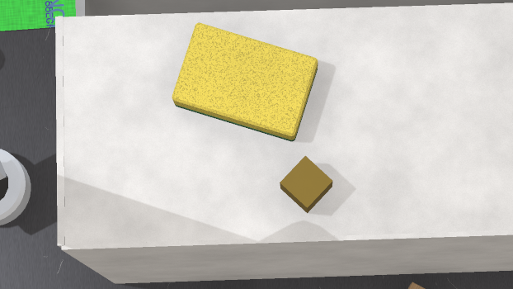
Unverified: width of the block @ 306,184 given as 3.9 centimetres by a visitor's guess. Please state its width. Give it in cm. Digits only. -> 3.3
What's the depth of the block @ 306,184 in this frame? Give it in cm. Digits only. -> 107.7
